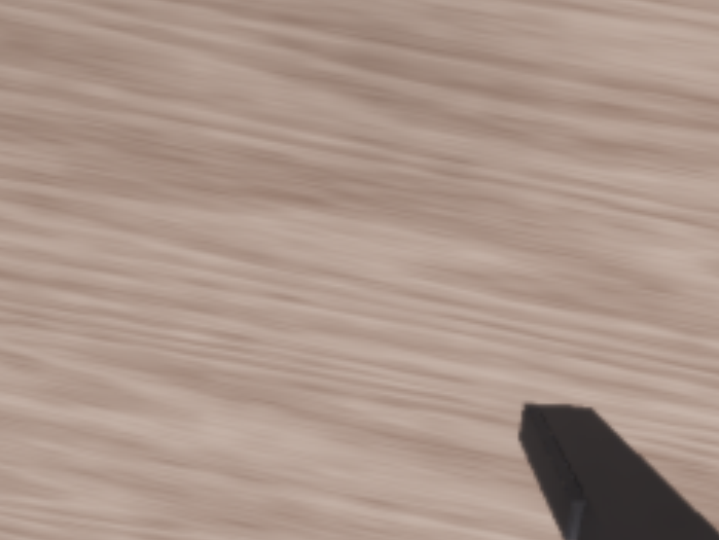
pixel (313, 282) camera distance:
17.4 cm
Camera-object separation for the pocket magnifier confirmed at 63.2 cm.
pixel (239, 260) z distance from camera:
17.3 cm
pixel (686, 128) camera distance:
17.1 cm
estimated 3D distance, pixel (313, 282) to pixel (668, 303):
6.1 cm
